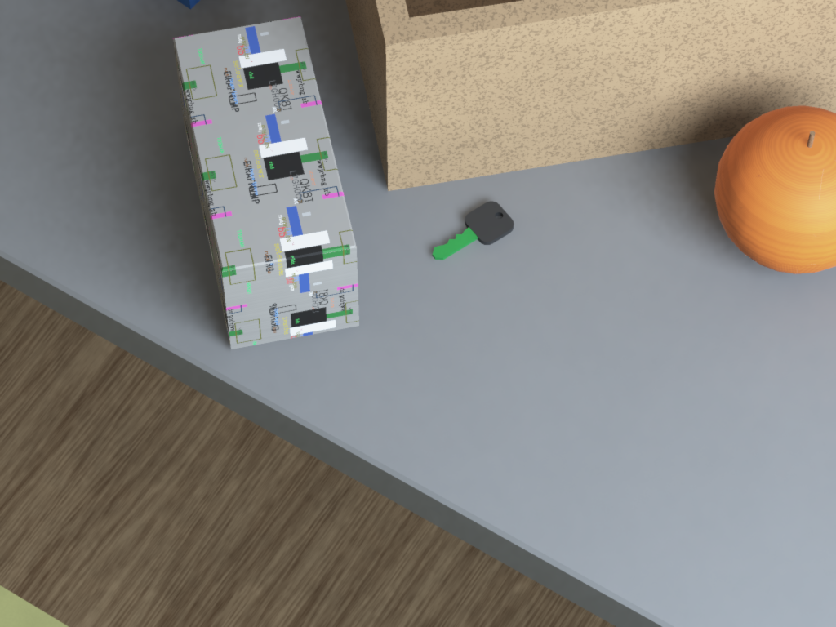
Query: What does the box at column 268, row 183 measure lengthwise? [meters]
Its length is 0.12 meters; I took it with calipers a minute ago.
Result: 0.12
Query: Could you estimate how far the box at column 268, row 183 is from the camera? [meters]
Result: 0.95
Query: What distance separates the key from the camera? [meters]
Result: 1
